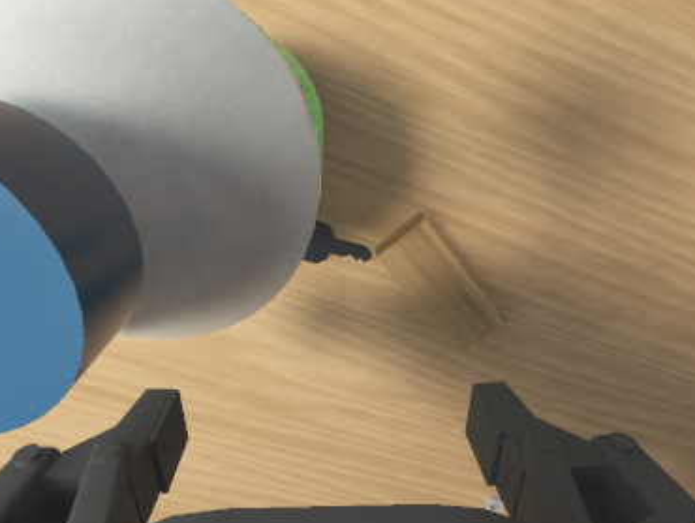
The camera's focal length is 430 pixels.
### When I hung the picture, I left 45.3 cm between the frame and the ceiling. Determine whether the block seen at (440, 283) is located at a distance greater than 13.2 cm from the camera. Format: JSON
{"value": true}

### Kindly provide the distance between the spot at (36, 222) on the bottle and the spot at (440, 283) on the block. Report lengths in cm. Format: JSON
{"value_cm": 17.6}

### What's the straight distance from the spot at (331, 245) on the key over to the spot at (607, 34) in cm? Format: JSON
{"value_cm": 13.4}

